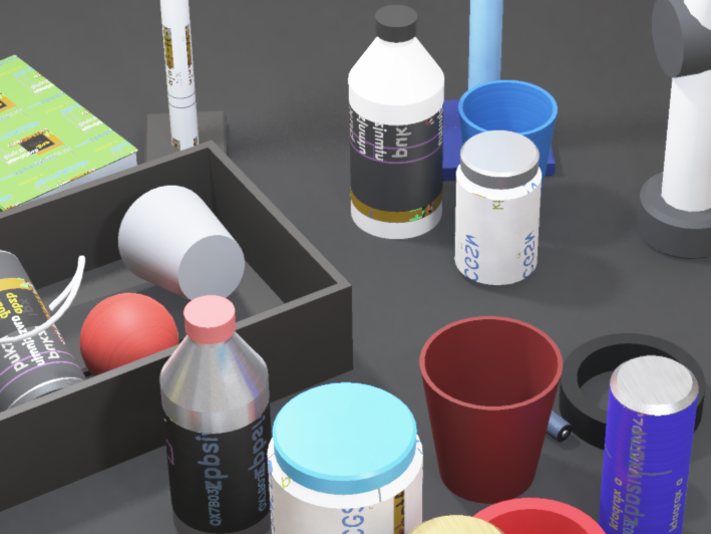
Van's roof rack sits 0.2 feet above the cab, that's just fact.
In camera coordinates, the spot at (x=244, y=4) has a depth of 6.2 feet.
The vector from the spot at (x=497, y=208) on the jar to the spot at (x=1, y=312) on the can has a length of 1.2 feet.
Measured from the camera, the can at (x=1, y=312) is 4.7 feet away.
